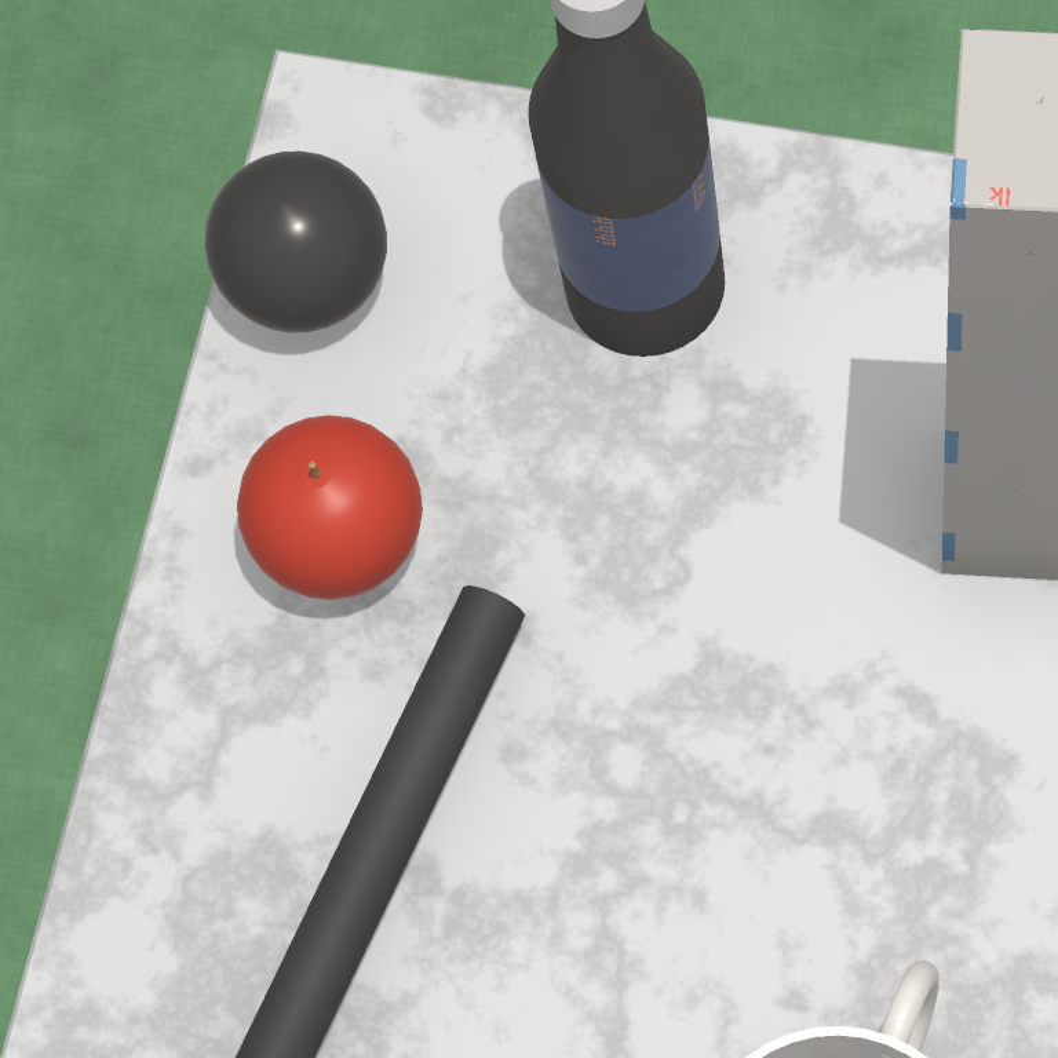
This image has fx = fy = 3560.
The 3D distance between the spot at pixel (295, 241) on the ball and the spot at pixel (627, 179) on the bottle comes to 5.9 inches.
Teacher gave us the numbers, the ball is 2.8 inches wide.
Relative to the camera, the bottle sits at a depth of 51.1 inches.
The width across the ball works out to 2.8 inches.
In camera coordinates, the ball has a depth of 54.8 inches.
